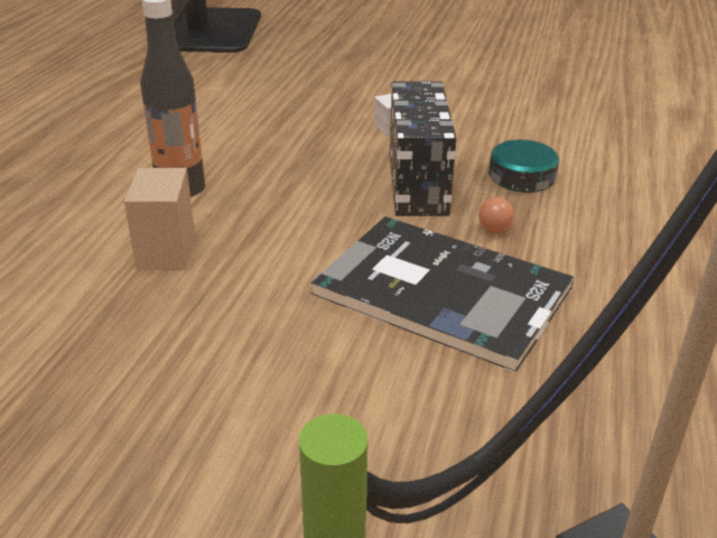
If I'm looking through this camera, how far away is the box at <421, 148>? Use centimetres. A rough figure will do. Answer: 90 centimeters
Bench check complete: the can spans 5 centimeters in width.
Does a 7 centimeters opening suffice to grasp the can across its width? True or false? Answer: true
